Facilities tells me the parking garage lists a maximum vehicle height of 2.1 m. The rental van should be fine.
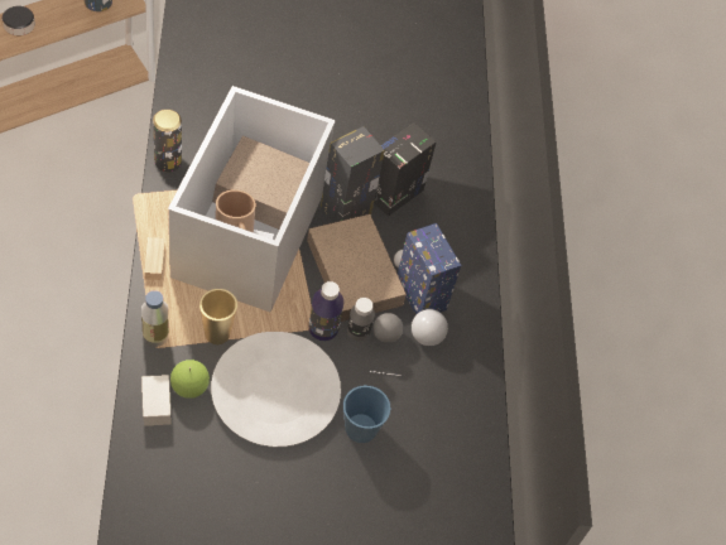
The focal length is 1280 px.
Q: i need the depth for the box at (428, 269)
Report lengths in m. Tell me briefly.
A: That's 2.26 m.
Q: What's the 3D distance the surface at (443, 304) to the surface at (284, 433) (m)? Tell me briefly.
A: The distance is about 0.4 m.
